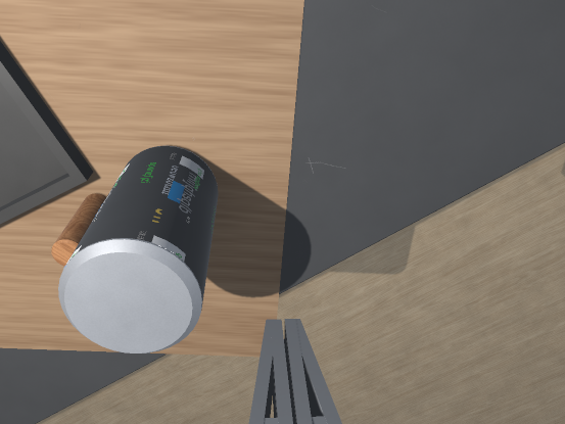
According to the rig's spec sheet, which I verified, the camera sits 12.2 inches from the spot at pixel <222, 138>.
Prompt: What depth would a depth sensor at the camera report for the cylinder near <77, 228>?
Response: 11.1 inches

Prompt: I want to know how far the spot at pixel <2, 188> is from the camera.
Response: 12.4 inches

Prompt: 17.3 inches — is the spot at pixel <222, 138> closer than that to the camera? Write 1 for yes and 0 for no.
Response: 1

